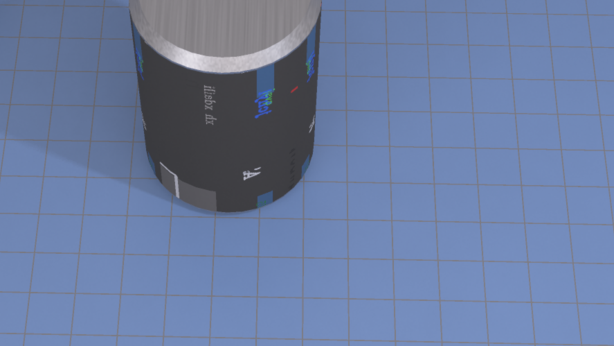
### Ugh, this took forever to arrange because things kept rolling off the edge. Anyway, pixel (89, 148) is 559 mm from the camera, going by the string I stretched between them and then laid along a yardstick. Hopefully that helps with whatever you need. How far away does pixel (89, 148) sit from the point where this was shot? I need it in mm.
559 mm

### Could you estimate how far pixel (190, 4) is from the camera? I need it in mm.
477 mm

